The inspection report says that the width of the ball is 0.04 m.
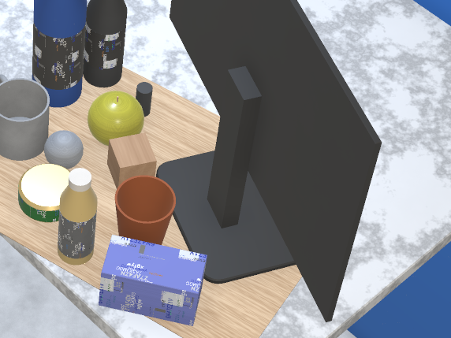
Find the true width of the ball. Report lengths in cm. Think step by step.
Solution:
Real span ≈ 4.0 cm (from the question)
No estimate is needed, so the answer is 4.0 cm.
